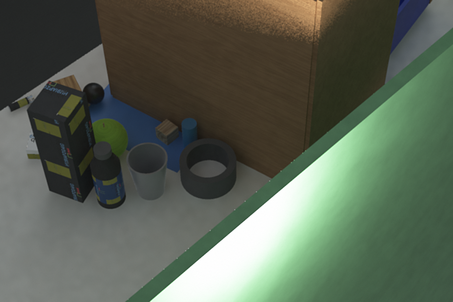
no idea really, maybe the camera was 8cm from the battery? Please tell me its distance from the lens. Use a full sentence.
The camera is separated from the battery by 174cm.
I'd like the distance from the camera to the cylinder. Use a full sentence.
The cylinder has a depth from the camera of 163cm.
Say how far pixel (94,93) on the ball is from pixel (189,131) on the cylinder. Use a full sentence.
Taking depth into account, pixel (94,93) on the ball and pixel (189,131) on the cylinder are 22cm apart.
